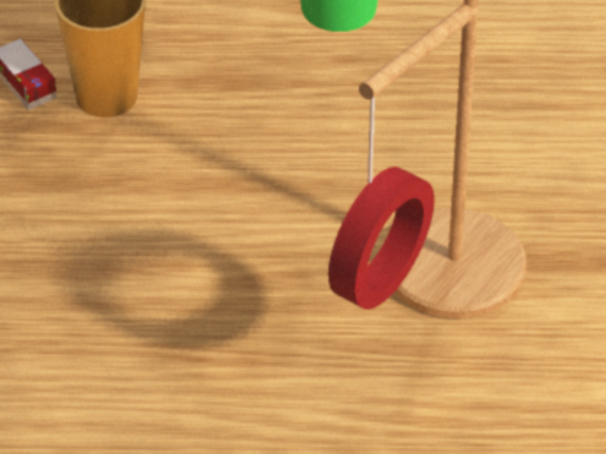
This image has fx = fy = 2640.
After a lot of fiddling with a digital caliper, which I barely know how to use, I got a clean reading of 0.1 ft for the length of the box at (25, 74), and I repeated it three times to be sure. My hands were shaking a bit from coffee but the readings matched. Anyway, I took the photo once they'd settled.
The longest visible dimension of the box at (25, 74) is 0.1 ft.
